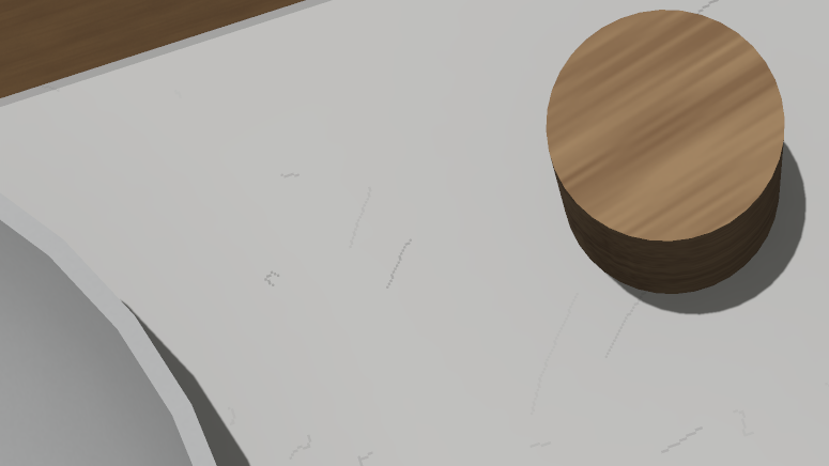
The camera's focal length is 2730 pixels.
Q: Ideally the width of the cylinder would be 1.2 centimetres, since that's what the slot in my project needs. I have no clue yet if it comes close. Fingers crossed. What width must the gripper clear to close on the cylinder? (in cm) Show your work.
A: Distance ~ 37.4 cm
Edges: (548, 146), (781, 157)
Span in the image = sqrt((781 - 548)**2 + (157 - 146)**2) = 233 px
True span = distance * span in the image / focal length = 37.4 * 233 / 2730 = 3.2 cm
